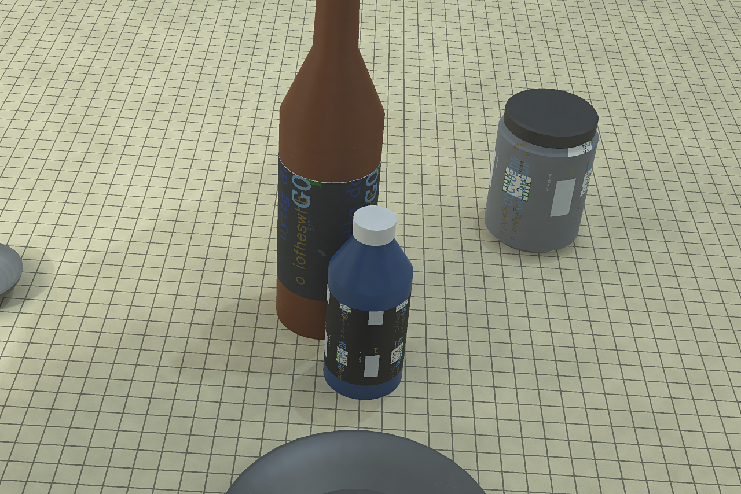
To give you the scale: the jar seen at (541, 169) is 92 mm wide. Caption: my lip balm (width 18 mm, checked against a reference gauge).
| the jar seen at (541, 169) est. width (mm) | 92 |
